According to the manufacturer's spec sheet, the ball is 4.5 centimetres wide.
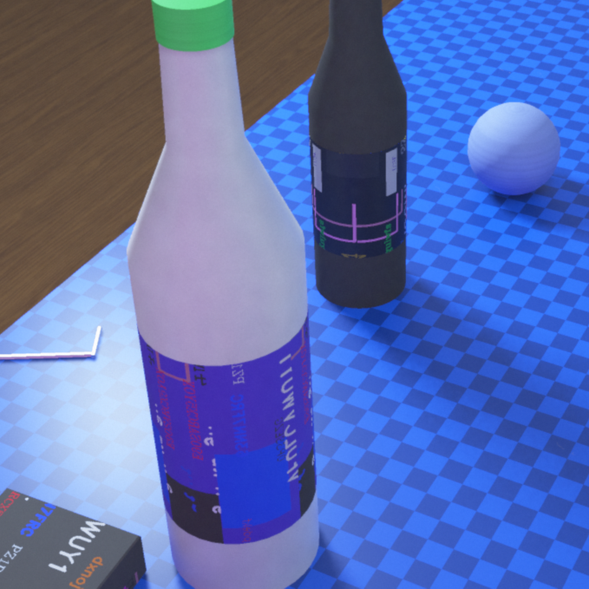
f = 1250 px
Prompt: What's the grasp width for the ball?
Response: 4.5 centimetres wide.

